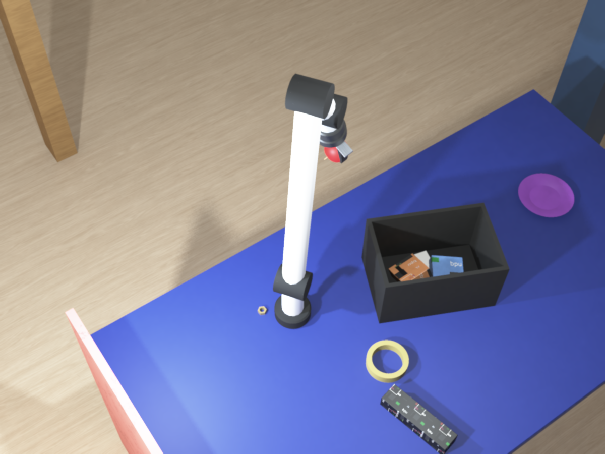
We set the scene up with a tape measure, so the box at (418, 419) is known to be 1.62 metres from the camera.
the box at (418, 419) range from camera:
1.62 metres
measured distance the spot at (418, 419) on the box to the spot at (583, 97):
1.4 metres
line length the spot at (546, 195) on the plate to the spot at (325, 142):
0.68 metres
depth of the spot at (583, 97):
2.59 metres
